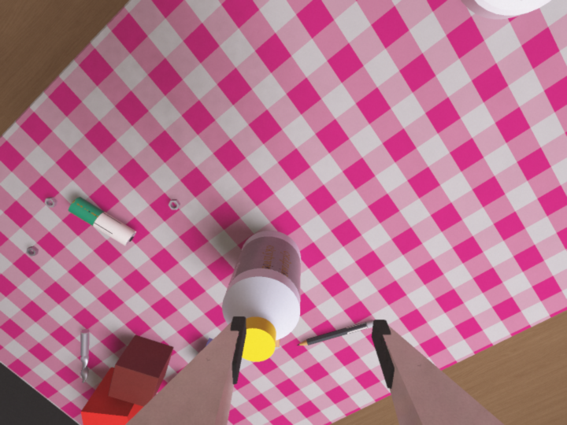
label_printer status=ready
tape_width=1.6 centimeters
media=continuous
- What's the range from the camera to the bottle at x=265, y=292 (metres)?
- ~0.266 metres.
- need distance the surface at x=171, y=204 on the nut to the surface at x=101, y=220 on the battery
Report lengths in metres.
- ~0.071 metres.
